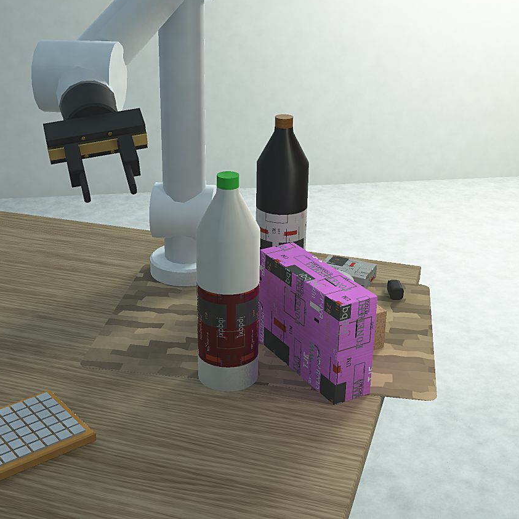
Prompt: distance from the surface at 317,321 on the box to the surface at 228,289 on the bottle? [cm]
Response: 13.5cm

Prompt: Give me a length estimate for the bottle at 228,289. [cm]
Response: 31.8cm

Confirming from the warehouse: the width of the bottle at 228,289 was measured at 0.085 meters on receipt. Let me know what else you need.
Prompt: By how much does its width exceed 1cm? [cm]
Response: 7.5cm

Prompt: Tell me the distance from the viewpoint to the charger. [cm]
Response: 148cm

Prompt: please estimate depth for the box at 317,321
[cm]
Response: 119cm

